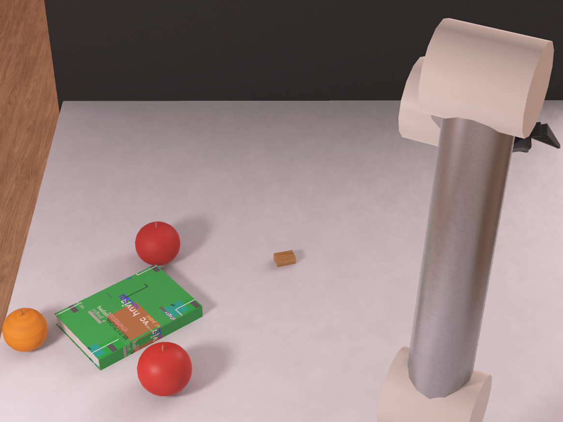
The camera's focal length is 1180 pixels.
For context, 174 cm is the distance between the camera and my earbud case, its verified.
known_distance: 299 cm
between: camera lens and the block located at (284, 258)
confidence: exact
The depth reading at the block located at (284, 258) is 299 cm.
